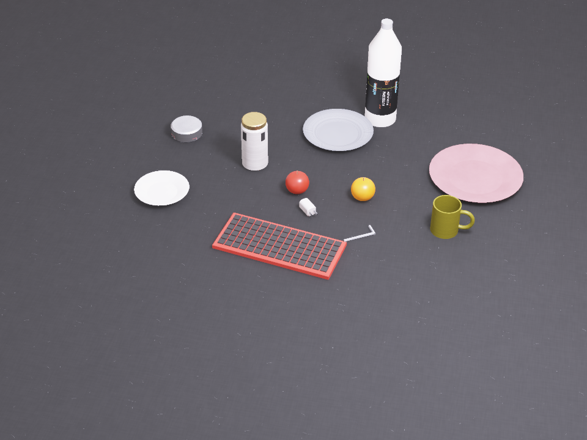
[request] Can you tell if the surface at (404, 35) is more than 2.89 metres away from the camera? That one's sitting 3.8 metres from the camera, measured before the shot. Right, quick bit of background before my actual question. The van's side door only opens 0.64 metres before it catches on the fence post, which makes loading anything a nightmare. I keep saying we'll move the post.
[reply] Yes
